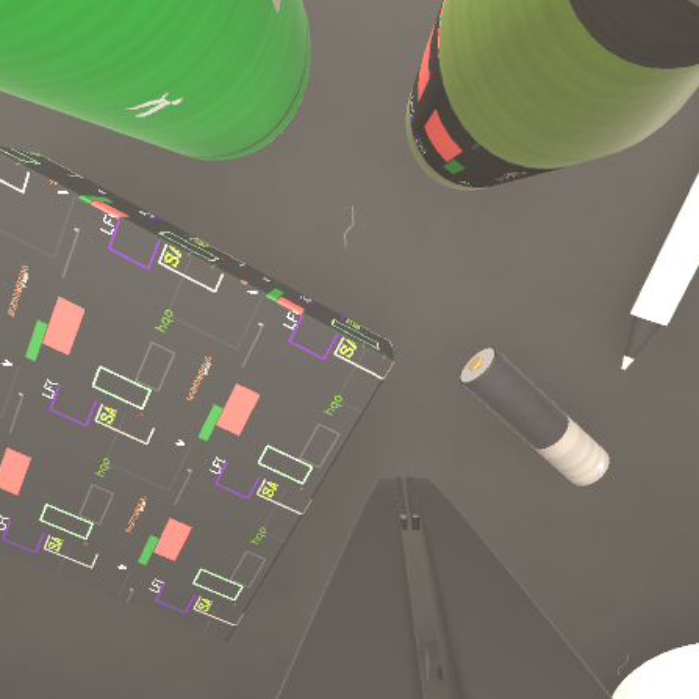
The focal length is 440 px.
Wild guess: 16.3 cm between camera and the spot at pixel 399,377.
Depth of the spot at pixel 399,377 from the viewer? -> 17.5 cm
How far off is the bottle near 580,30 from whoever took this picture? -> 5.3 cm
